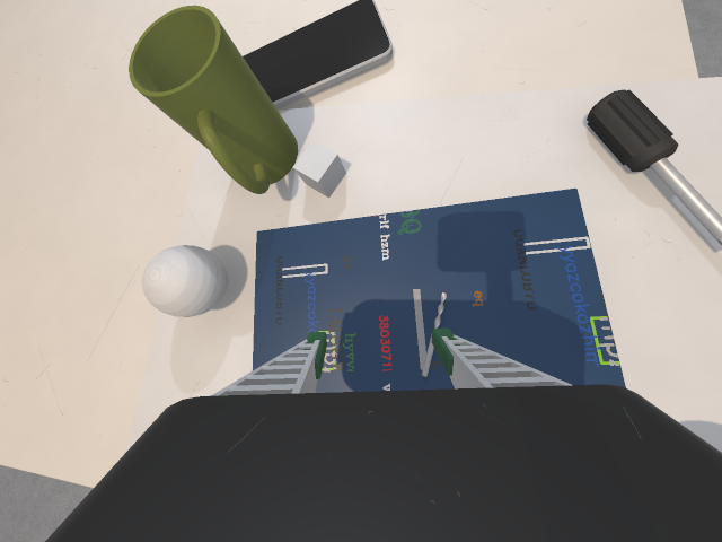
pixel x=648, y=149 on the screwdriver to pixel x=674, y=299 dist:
3.8 inches.
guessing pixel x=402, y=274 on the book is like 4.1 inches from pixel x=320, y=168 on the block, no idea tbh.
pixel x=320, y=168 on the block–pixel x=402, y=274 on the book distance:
4.2 inches.
